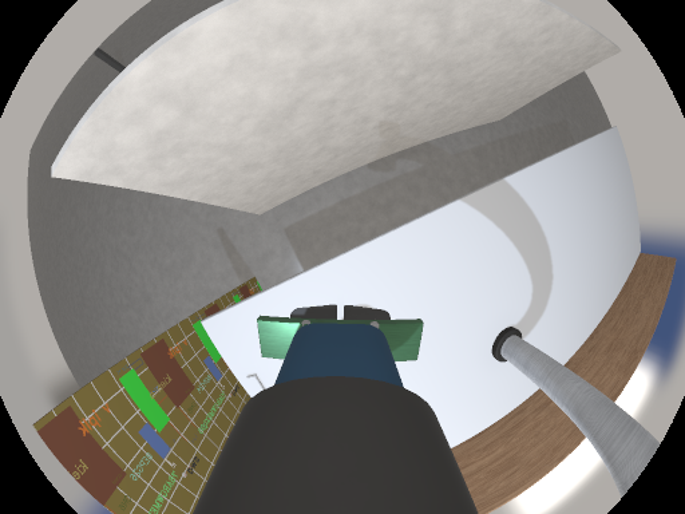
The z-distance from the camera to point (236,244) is 126.8 cm.
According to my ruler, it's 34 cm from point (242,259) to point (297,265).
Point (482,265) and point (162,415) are 78.9 cm apart.
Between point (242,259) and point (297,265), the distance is 34 cm.
